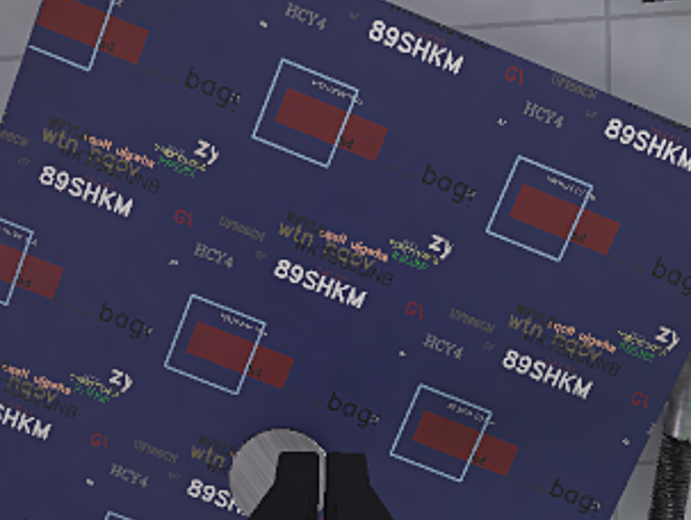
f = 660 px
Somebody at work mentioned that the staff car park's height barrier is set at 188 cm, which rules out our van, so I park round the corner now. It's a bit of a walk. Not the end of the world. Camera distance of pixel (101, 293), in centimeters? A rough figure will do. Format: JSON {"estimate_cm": 14}
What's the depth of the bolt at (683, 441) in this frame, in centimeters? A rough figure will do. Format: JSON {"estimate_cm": 16}
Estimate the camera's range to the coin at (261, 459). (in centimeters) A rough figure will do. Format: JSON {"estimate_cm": 14}
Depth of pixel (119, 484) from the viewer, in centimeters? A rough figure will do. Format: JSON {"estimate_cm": 15}
